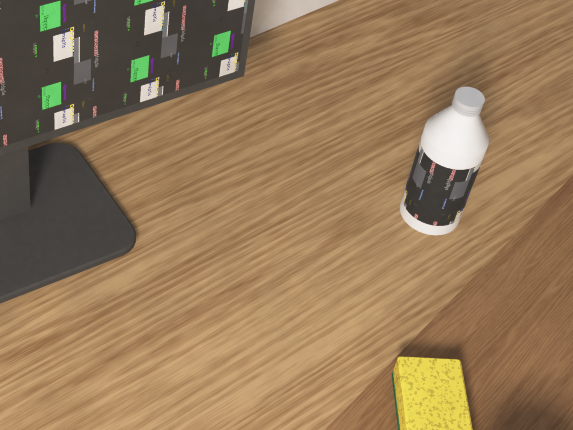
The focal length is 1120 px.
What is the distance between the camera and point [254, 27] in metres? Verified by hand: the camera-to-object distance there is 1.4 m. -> 1.4 m
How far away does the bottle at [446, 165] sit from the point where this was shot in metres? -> About 1.147 m
